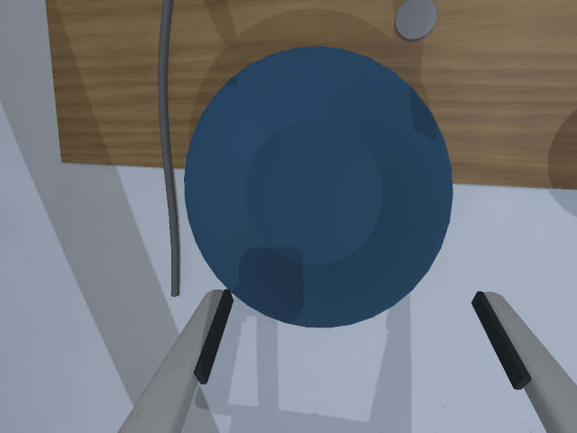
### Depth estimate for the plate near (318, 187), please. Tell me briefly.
18 centimeters.

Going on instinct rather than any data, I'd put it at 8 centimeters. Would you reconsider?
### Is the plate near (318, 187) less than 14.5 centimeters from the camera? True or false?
false

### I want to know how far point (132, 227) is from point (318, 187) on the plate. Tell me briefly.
roughly 17.5 centimeters

